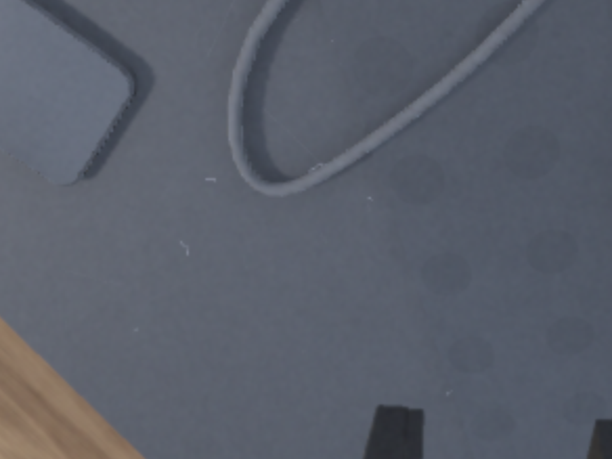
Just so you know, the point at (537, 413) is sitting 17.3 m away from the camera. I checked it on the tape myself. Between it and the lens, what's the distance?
I think there's been a mix-up: it looks like 17.3 inches, not 17.3 m.
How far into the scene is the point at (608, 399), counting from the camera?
Somewhere near 16.8 inches.
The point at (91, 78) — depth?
Around 14.8 inches.
